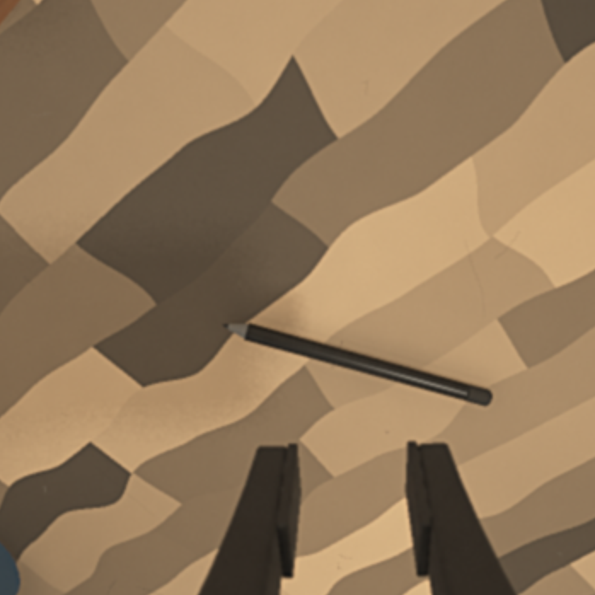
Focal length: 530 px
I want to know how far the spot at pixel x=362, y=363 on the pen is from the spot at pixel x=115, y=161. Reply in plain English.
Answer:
Straight line: 11.2 centimeters.
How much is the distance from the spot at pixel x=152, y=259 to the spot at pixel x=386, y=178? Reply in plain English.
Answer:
approx 8.9 centimeters
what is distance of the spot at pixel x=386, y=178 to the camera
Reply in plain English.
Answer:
Somewhere near 17.9 centimeters.
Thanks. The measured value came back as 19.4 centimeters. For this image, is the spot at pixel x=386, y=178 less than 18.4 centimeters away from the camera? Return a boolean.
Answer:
false
